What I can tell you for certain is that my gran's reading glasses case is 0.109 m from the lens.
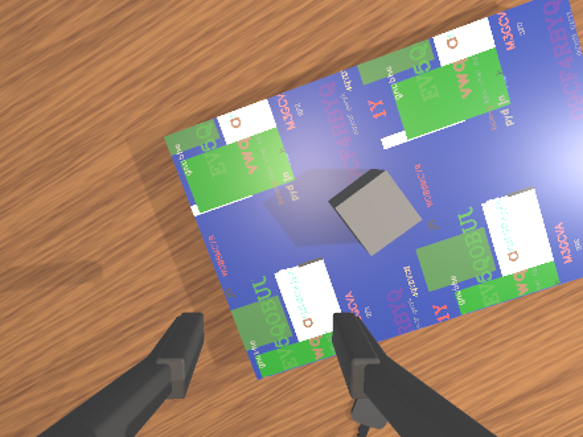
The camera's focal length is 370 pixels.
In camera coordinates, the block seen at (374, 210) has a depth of 0.183 m.
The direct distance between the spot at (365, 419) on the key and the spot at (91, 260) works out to 0.211 m.
